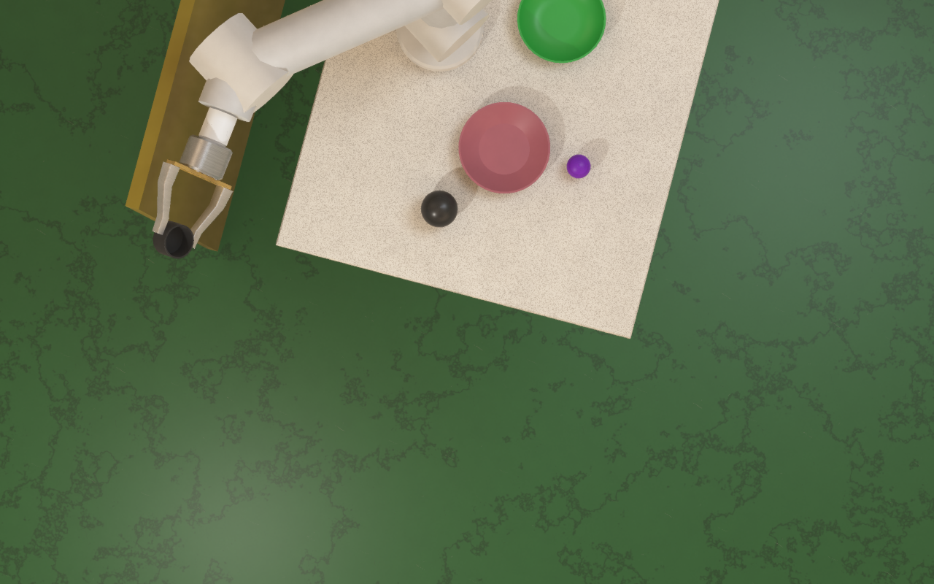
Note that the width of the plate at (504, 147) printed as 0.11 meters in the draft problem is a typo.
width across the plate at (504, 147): 0.14 meters
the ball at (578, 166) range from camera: 3.85 meters
